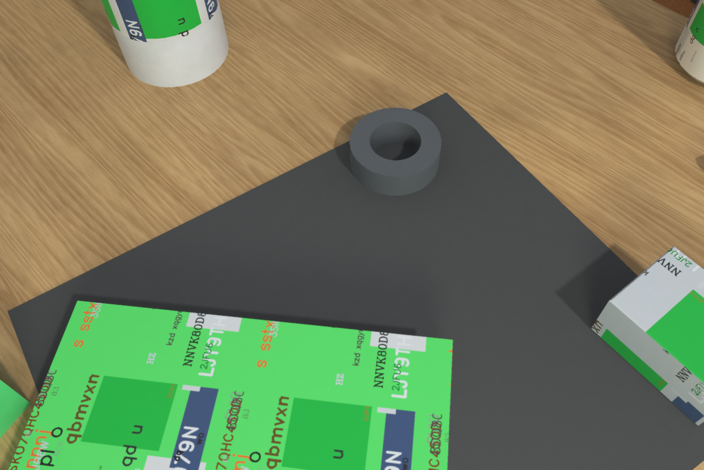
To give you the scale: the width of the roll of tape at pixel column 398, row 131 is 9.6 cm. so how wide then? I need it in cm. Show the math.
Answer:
True size ≈ 9.6 cm (from the question)
No estimate is needed, so the answer is 9.6 cm.
